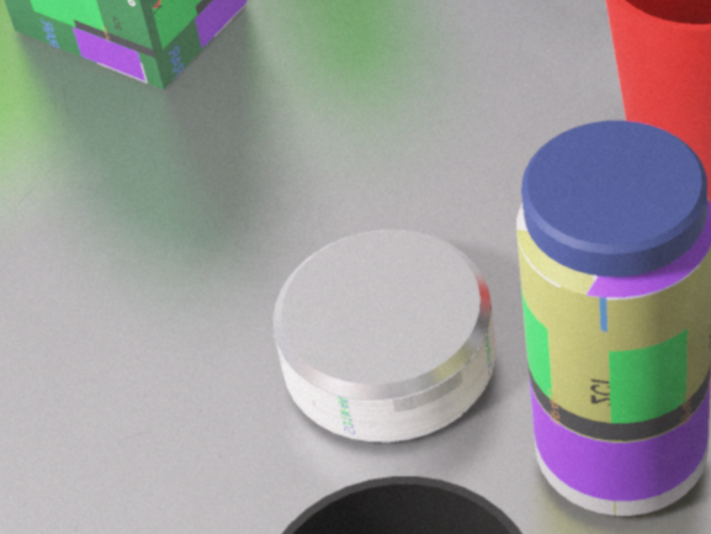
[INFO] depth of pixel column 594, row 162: 0.587 m
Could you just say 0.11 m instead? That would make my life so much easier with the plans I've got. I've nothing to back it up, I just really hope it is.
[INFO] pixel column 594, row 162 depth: 0.587 m
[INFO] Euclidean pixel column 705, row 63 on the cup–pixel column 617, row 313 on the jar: 0.151 m
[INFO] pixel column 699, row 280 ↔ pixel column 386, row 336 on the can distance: 0.149 m
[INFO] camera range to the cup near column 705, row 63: 0.691 m
